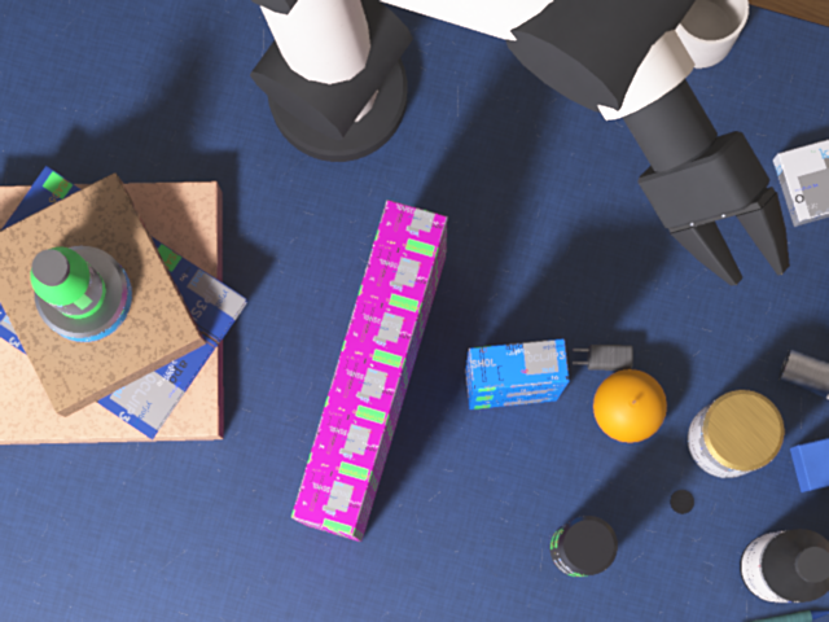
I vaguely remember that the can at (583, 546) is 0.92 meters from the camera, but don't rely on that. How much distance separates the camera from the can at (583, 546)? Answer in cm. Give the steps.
Actual size: about 6.1 cm
Edge pixels: (555, 561), (613, 532)
Size in pixels = sqrt((613 - 555)^2 + (561 - 532)^2) = 65 px
Focal length: about 1870 px
Distance from the camera = focal length * actual size / size in pixels = 1870 * 6.1 / 65 = 175.5 cm
